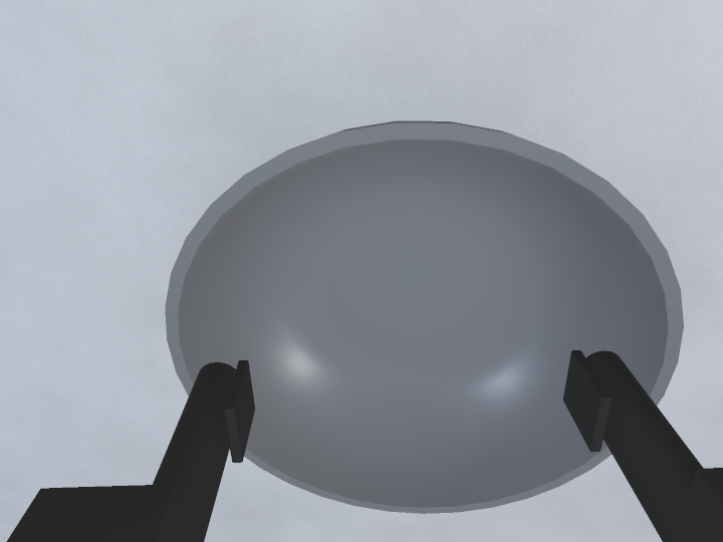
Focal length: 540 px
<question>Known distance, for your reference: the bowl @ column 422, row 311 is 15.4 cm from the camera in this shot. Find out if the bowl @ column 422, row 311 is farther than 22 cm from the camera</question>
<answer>no</answer>
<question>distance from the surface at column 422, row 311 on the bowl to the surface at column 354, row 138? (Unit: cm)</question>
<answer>It comes to 7 cm.</answer>
